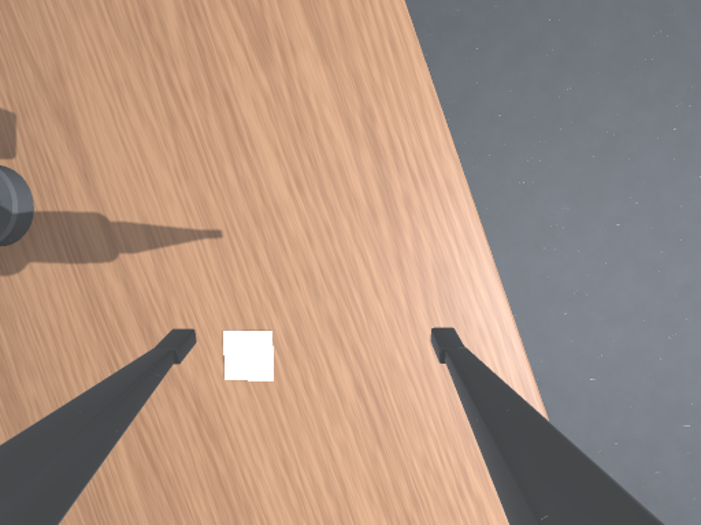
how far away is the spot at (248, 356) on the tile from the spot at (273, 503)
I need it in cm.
About 16.2 centimeters
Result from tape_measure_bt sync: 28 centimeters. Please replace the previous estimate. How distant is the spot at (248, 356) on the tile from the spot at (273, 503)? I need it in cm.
28 centimeters
